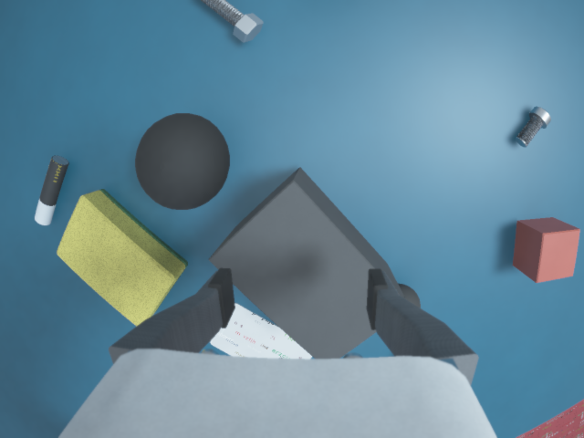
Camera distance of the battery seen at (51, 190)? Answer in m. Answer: 0.259 meters
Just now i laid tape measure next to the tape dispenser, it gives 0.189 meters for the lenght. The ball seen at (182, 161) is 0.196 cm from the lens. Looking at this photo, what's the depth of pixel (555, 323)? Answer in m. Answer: 0.274 meters
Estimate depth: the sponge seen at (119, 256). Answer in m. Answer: 0.249 meters
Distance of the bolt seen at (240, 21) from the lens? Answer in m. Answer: 0.214 meters
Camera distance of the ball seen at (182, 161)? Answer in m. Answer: 0.196 cm can't be right. It looks like about 0.196 meters.
